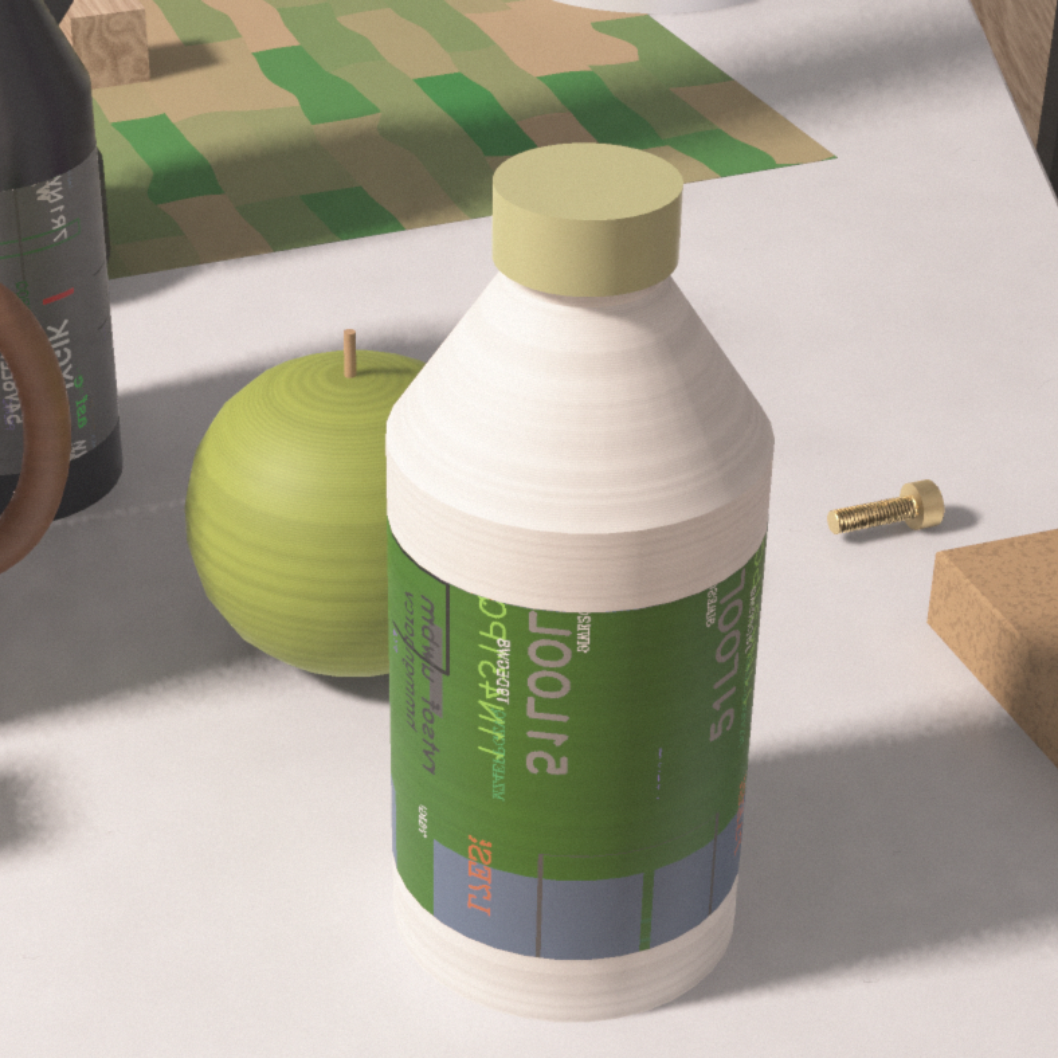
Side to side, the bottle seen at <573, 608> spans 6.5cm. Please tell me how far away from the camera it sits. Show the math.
True size ≈ 6.5 cm (given)
Edges: (388, 583), (761, 583)
Apparent size = 761 - 388 = 373 px
Focal length ≈ 2380 px
Depth = focal length * true size / apparent size = 2380 * 6.5 / 373 = 41.5 cm
